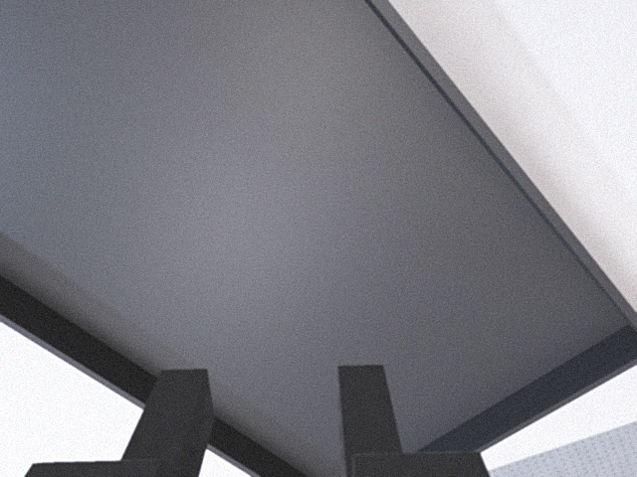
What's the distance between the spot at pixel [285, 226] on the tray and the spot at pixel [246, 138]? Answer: 0.04 metres
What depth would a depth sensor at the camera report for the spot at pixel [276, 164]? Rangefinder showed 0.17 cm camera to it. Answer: That 0.17 cm doesn't fit this picture. I'd estimate 0.17 metres.
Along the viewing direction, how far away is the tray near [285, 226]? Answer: 0.18 metres
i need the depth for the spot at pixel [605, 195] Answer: 0.17 metres
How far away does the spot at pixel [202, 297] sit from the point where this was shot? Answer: 0.19 metres
